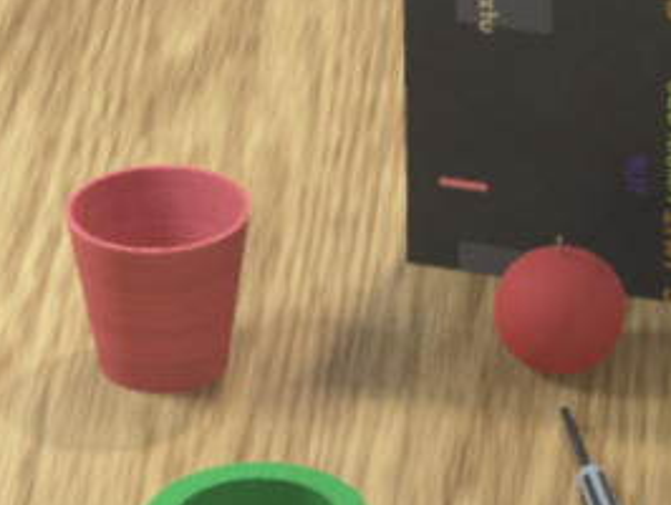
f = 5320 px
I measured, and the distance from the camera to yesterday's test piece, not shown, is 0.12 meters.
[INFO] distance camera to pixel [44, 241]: 2.72 meters
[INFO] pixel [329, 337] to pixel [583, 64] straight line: 0.18 meters
